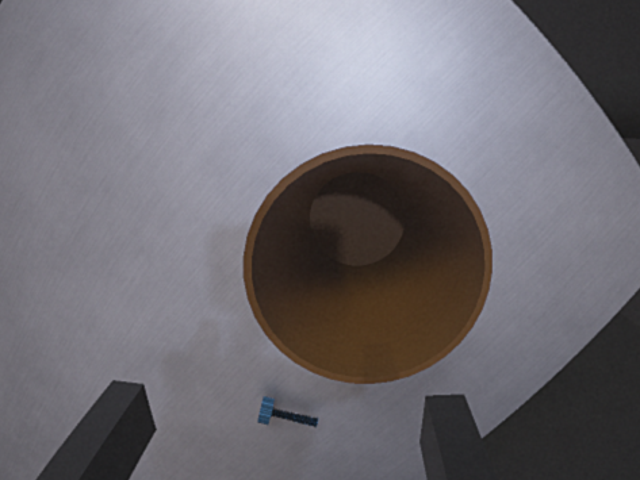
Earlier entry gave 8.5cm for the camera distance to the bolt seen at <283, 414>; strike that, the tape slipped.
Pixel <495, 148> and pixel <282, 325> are 16.6cm apart.
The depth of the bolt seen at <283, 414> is 26.9cm.
